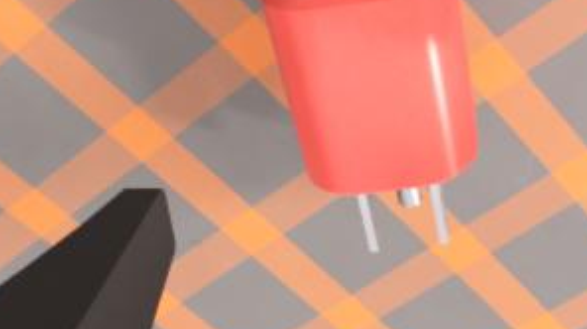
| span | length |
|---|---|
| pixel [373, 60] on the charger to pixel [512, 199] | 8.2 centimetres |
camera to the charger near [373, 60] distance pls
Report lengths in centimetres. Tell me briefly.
It's 16 centimetres away.
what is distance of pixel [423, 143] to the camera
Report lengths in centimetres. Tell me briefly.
That's 17 centimetres.
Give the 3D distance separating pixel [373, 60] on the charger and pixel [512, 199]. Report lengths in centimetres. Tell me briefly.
That's given as 8.2 centimetres.
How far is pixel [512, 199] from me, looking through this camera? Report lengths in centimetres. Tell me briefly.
22.4 centimetres.
